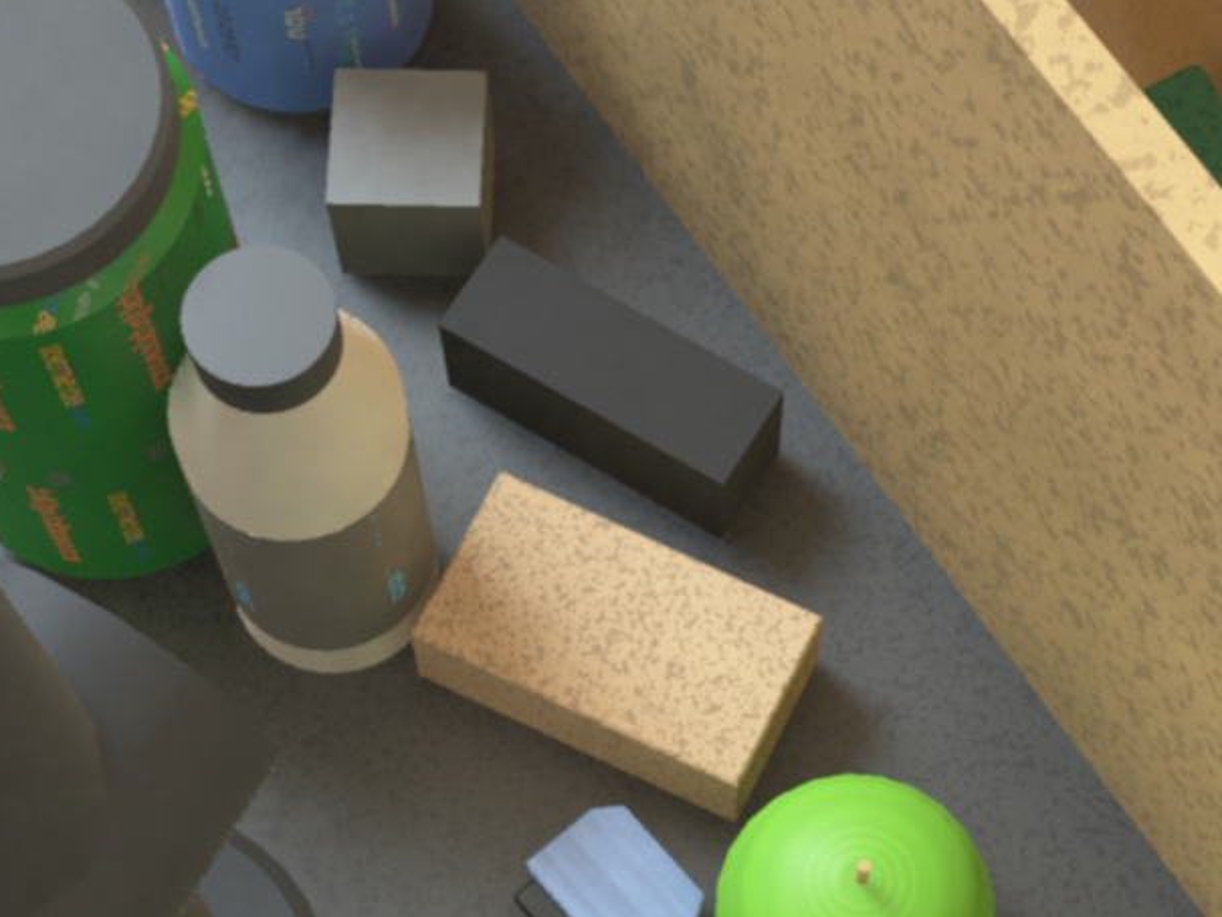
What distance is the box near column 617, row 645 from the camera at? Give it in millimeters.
676 millimeters
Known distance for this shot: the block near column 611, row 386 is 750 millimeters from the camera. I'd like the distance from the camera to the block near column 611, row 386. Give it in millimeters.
750 millimeters
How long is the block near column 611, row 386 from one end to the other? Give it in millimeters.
88 millimeters
